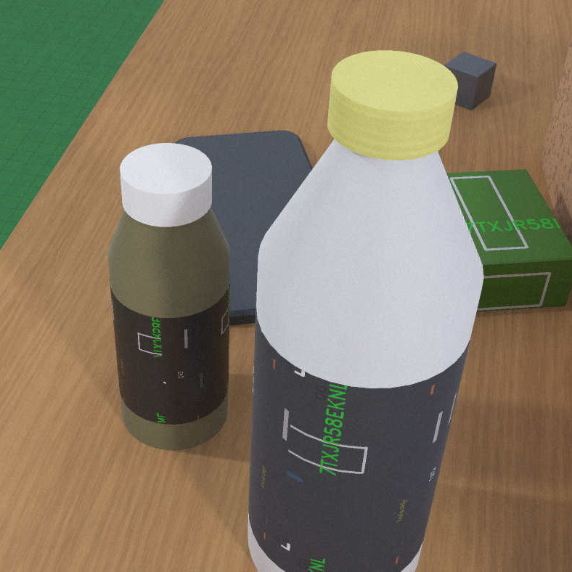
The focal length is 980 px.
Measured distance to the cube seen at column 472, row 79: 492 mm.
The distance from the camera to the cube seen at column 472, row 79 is 492 mm.
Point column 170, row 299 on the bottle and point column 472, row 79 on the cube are 270 mm apart.
